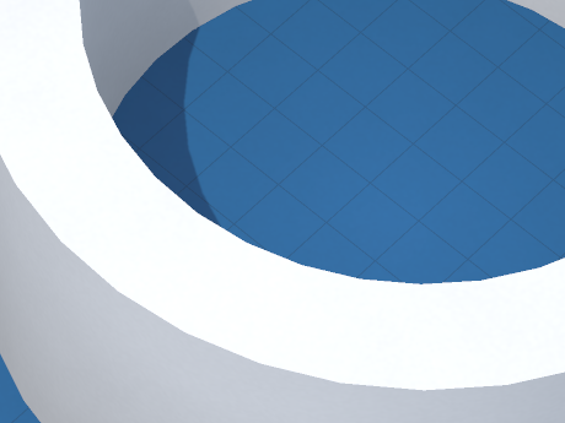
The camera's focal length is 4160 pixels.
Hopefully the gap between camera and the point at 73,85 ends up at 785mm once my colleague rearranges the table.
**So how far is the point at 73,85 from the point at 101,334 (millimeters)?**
28 mm

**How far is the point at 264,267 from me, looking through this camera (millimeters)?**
455 mm

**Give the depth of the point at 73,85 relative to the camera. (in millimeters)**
467 mm

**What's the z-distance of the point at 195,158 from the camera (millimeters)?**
520 mm

